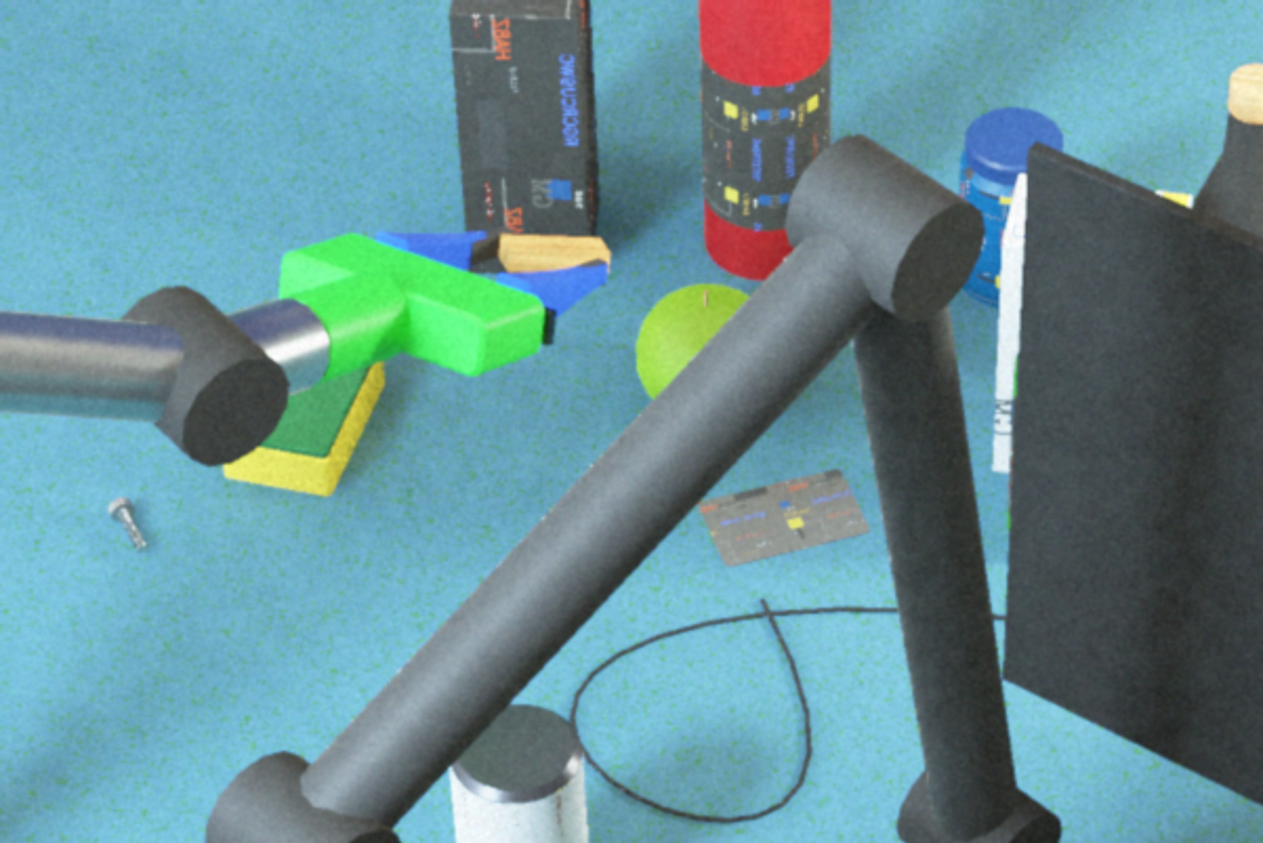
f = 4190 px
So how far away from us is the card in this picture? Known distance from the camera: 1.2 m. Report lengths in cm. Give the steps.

Depth = 120.0 cm (from the question)
No estimate is needed, so the answer is 120.0 cm.
